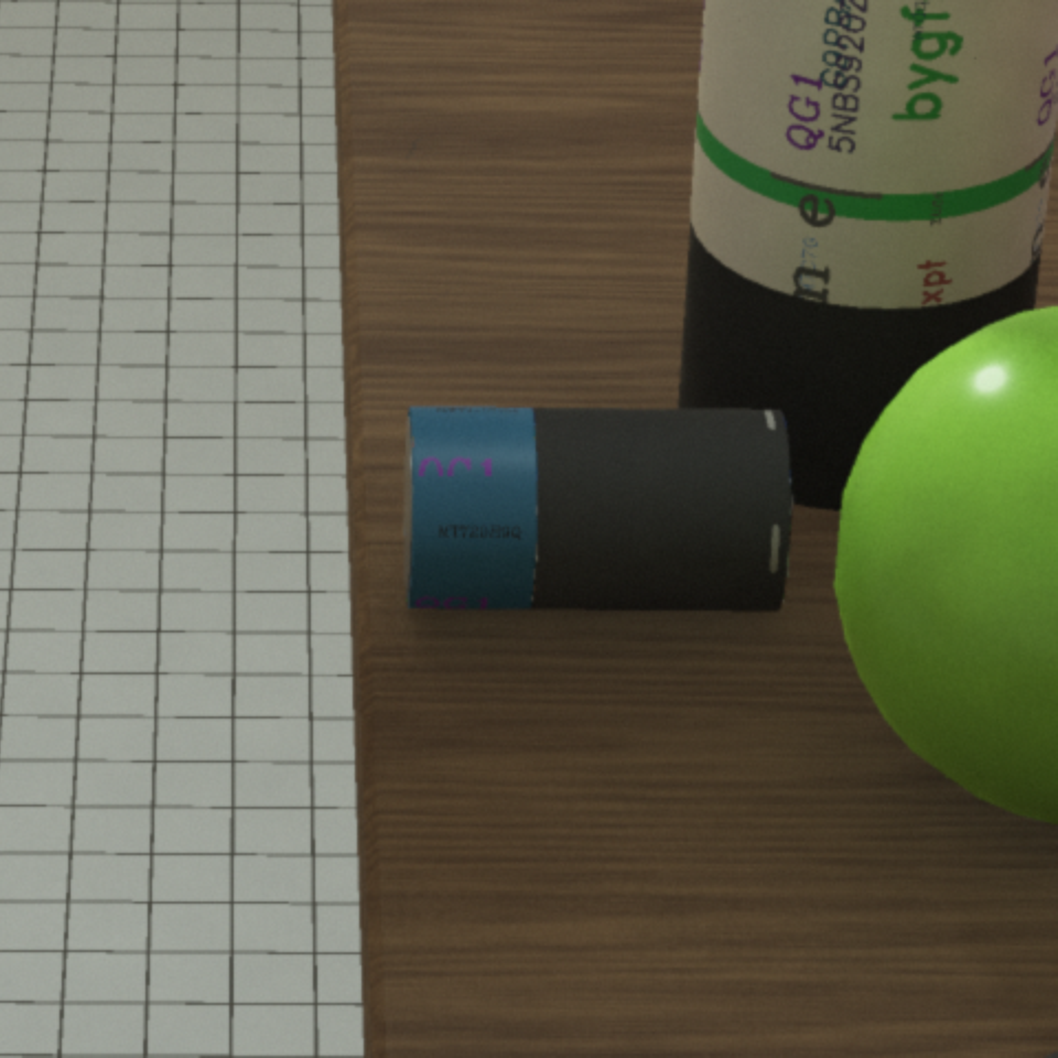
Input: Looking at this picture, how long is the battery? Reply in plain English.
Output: It's 0.062 m long.
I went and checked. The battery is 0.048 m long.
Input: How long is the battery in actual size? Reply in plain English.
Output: It's 0.048 m.
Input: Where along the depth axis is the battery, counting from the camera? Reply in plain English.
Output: 0.594 m from the camera.
